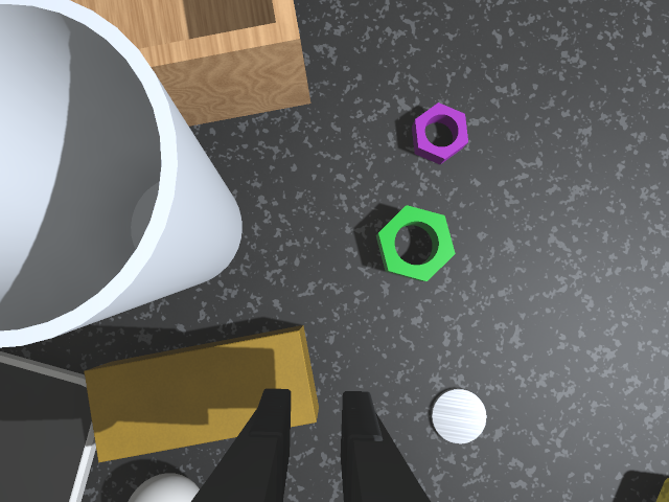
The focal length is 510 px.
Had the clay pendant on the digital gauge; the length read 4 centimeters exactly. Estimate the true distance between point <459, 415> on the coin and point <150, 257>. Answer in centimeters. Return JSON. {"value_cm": 14.9}
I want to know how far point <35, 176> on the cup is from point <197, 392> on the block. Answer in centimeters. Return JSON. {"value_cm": 8.9}
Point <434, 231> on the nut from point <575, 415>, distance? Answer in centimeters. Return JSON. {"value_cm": 9.1}
